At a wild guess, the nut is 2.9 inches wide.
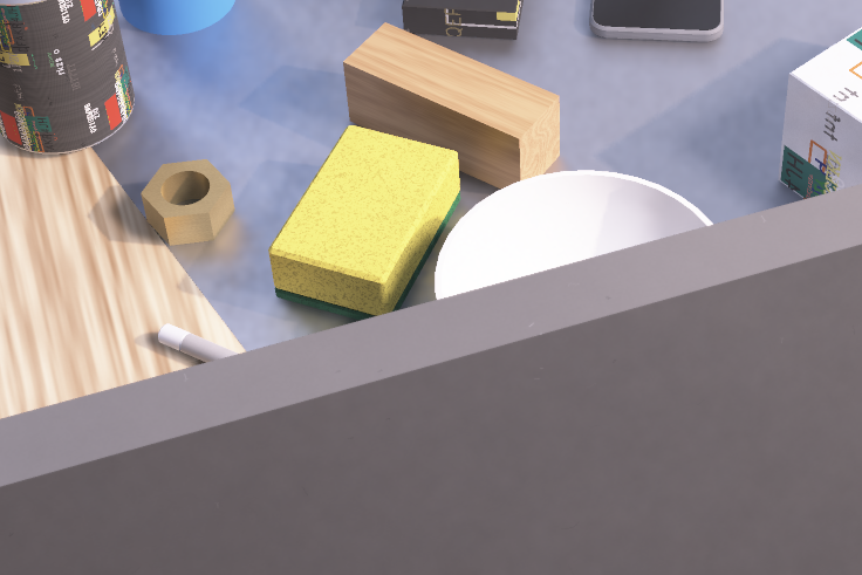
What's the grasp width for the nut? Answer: roughly 1.7 inches
